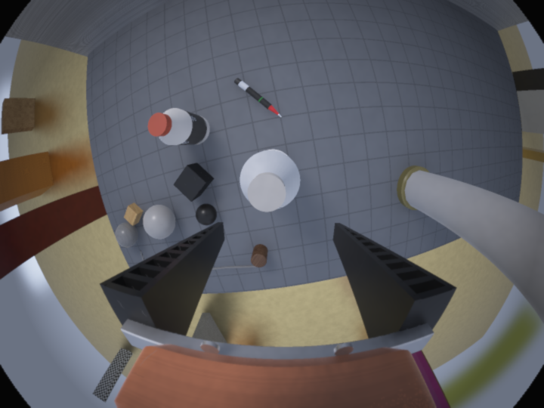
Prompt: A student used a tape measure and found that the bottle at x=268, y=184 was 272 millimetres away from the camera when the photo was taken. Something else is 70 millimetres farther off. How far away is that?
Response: 342 millimetres

